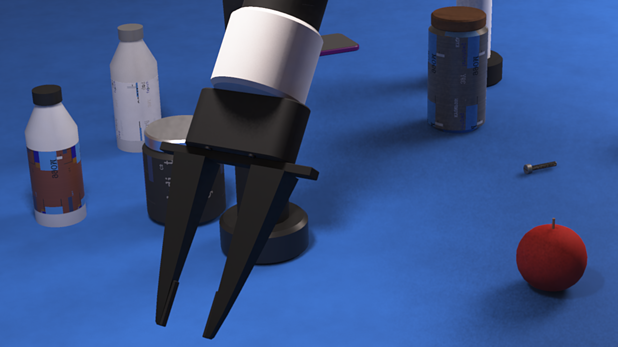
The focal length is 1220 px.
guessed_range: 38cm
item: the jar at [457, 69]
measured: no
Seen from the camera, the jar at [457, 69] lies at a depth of 147cm.
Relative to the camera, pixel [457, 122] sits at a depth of 149cm.
